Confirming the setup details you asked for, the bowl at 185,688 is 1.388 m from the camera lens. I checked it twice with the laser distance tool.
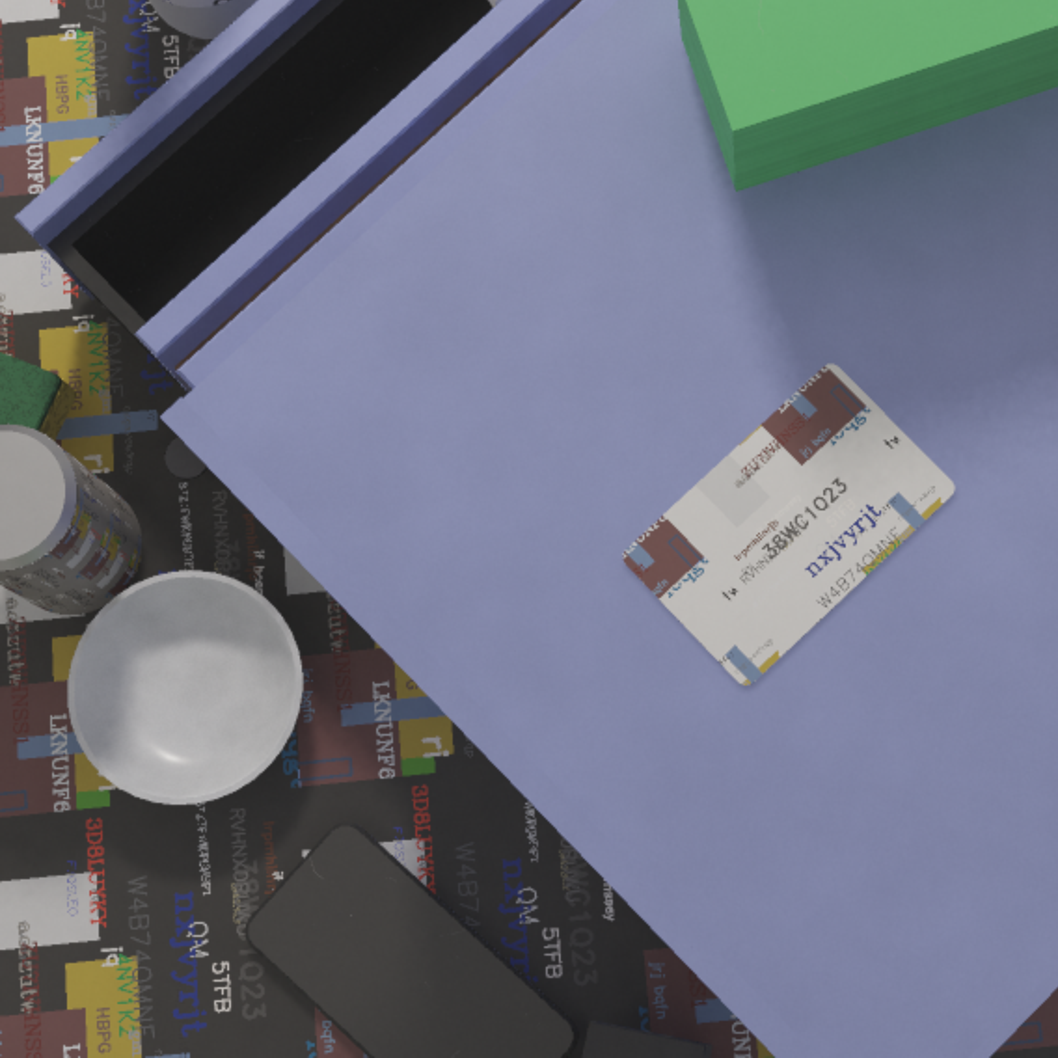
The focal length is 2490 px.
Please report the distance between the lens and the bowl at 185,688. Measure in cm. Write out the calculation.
Distance from the camera = 138.8 cm (given)
No estimate is needed, so the answer is 138.8 cm.
